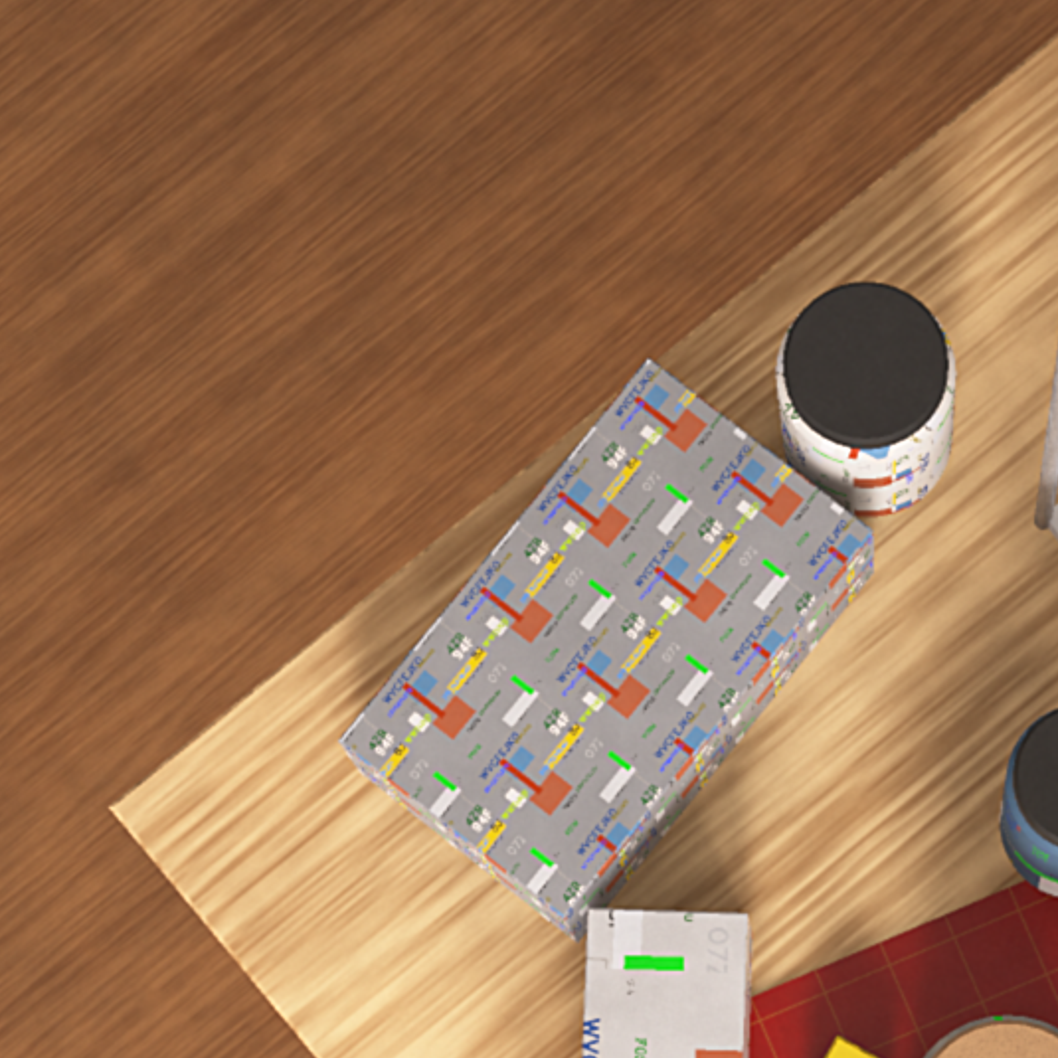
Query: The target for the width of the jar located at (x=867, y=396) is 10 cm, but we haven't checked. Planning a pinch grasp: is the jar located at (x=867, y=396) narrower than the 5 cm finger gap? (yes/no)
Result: no
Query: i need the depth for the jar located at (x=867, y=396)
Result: about 214 cm
